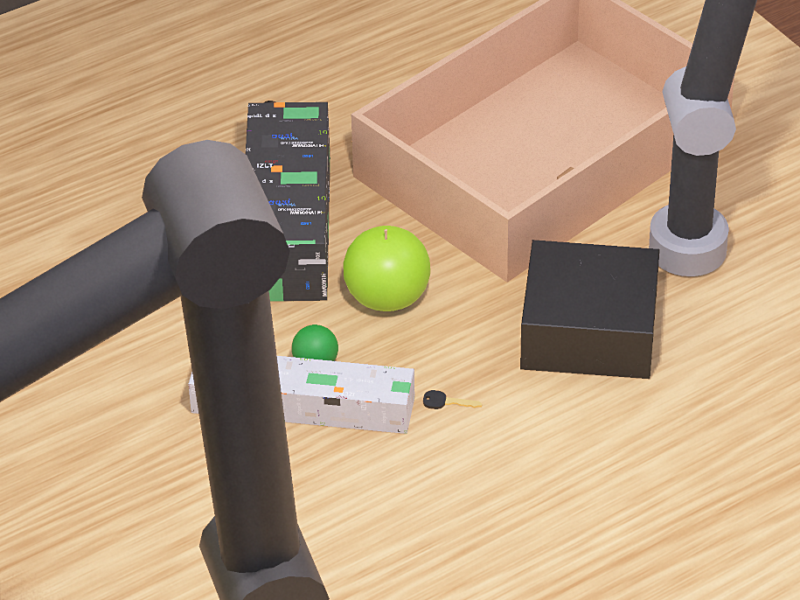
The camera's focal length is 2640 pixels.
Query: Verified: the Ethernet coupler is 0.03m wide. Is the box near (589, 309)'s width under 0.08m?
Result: no
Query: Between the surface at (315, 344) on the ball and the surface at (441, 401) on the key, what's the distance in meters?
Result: 0.12m
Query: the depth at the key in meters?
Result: 2.22m
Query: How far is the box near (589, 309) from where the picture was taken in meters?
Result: 2.24m
